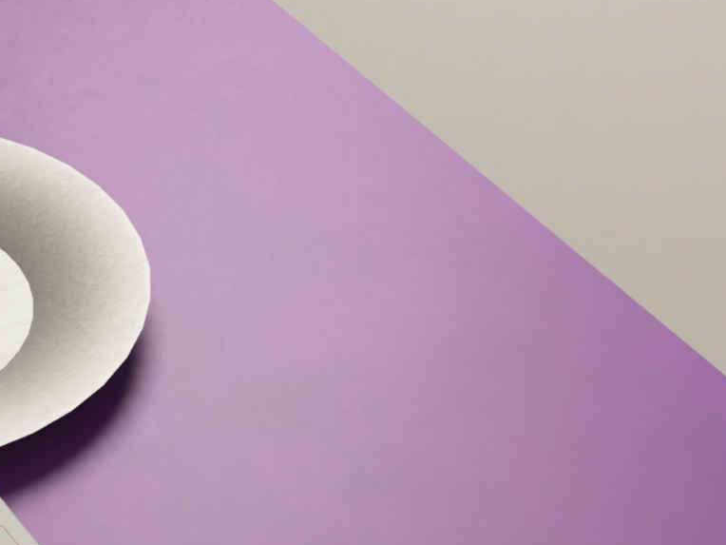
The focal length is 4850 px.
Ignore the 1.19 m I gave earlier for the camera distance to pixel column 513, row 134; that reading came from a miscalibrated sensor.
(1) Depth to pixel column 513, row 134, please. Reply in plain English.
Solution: Maybe 1.96 m.
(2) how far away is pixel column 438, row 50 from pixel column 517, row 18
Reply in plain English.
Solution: Approximately 0.04 m.
